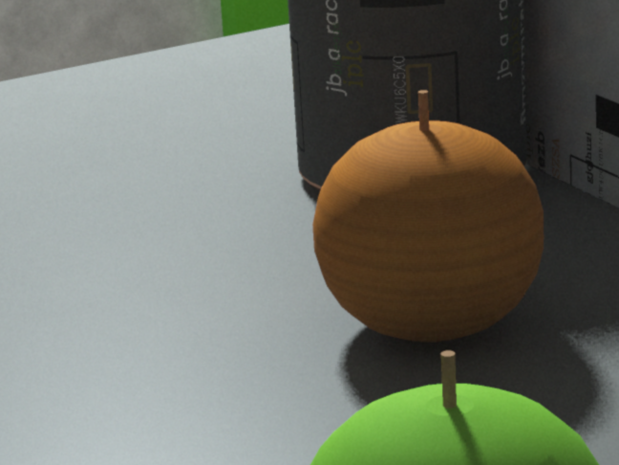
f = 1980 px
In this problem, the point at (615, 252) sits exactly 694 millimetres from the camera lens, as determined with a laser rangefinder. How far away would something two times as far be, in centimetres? That comes to 138.8 centimeters.
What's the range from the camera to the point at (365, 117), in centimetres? That's 73.3 centimeters.
